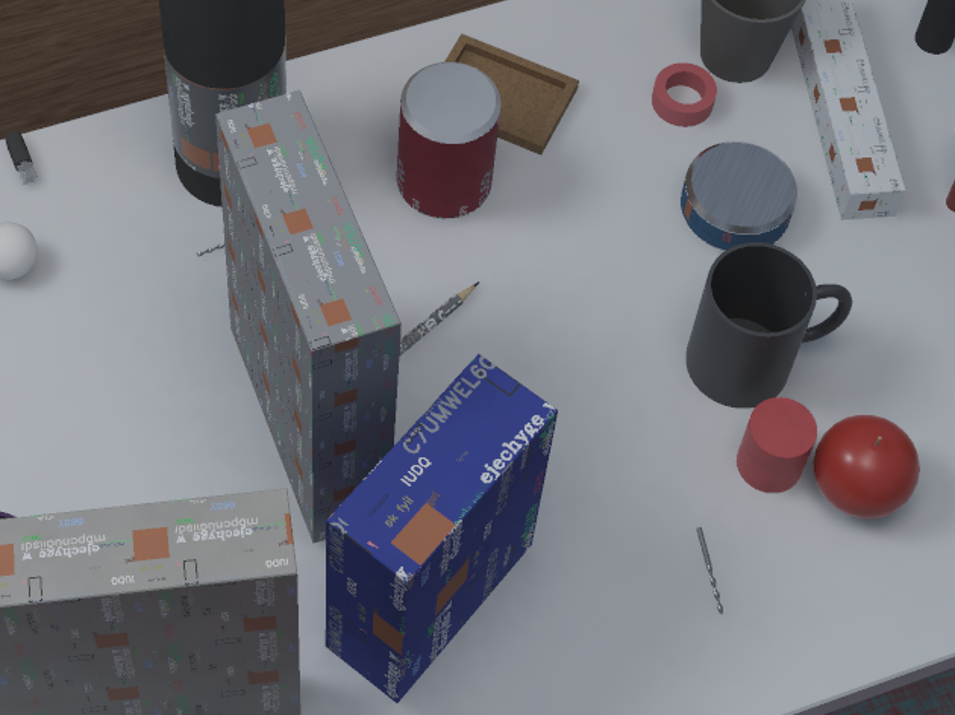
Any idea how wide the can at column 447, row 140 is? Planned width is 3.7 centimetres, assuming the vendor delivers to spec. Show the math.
Distance ≈ 157.5 cm
Edge pixels: (399, 137), (496, 143)
Size in the image = √((496 - 399)² + (143 - 137)²) = 97 px
Focal length ≈ 2140 px
True size = distance · size in the image / focal length = 157.5 · 97 / 2140 = 7.1 cm
